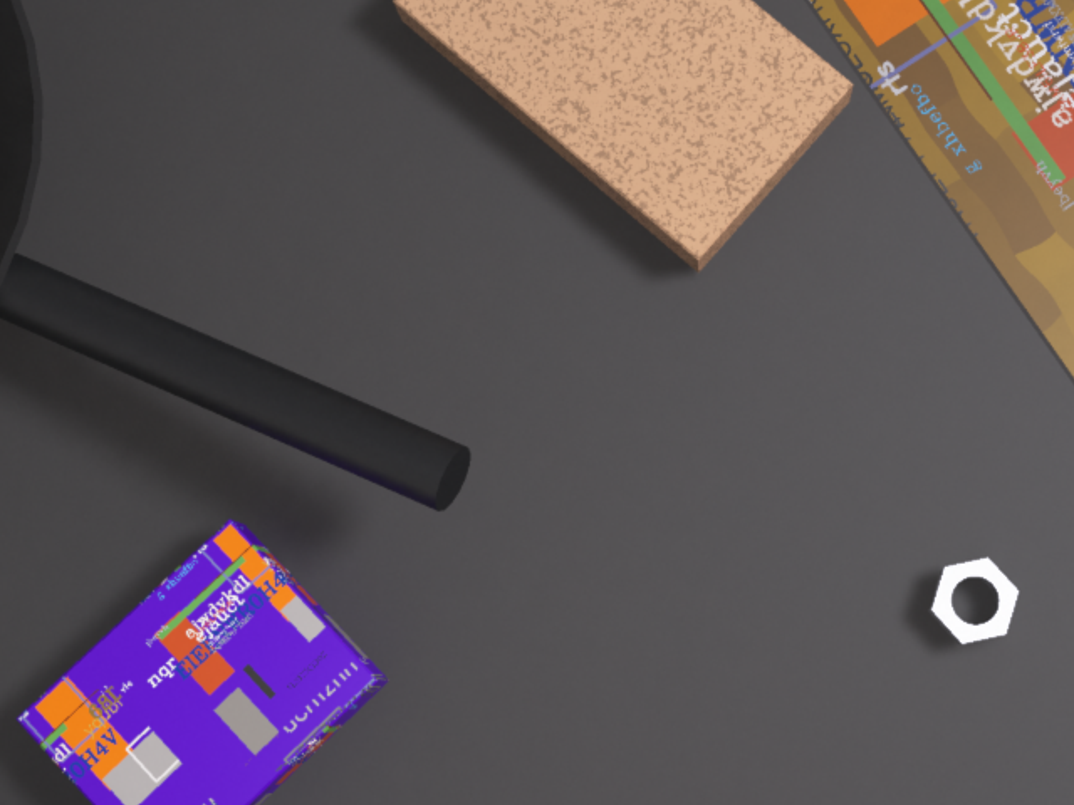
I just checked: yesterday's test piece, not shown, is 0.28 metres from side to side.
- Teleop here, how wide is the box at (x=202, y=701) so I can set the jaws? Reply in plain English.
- The box at (x=202, y=701): about 0.094 metres.
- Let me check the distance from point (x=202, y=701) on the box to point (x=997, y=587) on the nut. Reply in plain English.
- Close to 0.263 metres.
